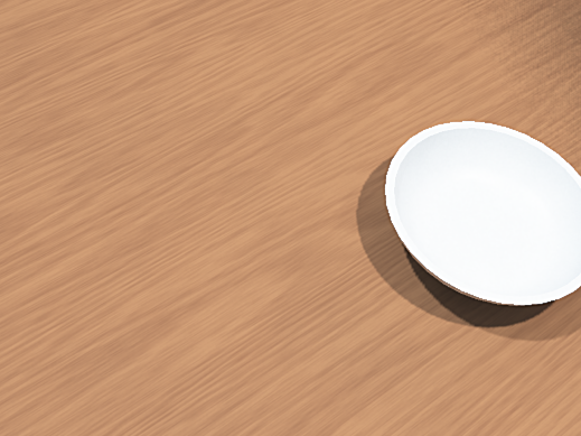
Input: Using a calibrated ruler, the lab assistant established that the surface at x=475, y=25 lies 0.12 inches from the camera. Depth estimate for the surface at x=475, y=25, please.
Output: 0.12 inches can't be right. It looks like about 18.4 inches.
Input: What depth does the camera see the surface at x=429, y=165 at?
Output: 15.8 inches
